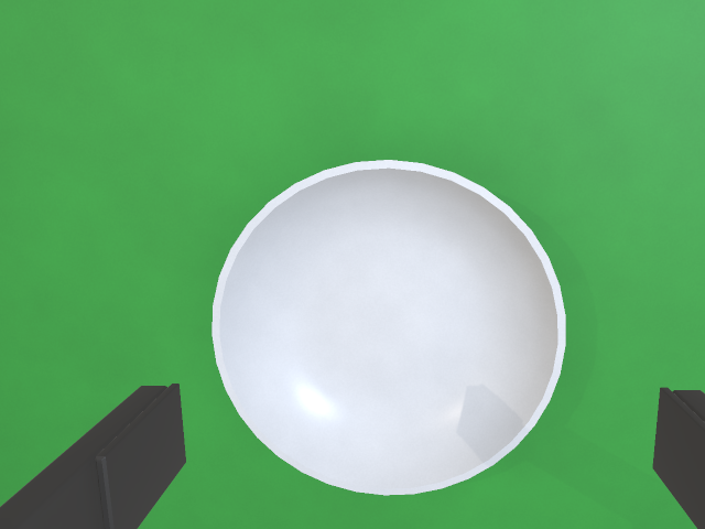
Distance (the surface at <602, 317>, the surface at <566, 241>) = 4 centimeters.
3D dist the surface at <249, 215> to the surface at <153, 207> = 4 centimeters.
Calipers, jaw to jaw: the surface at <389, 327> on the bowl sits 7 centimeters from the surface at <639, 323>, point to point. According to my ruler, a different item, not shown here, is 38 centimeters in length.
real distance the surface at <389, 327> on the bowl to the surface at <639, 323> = 7 centimeters.
